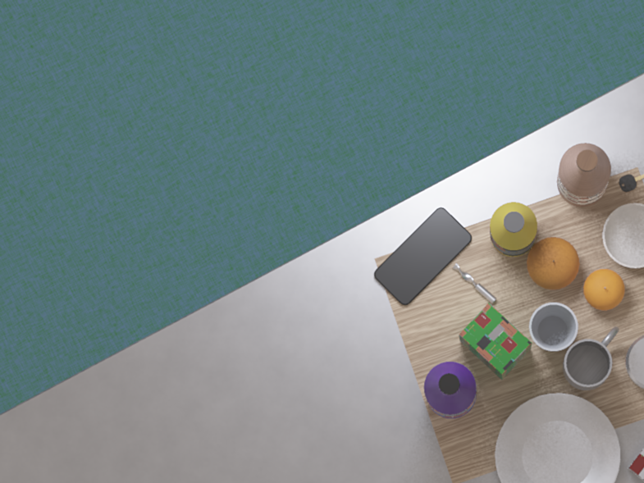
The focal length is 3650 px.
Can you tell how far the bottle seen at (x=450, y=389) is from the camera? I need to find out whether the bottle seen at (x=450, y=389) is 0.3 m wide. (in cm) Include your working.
Physical span ≈ 7.5 cm
Edge pixels: (424, 390), (476, 390)
Span in pixels = 476 − 424 = 52 px
Depth = focal length × physical span / span in pixels = 3650 × 7.5 / 52 = 526.4 cm
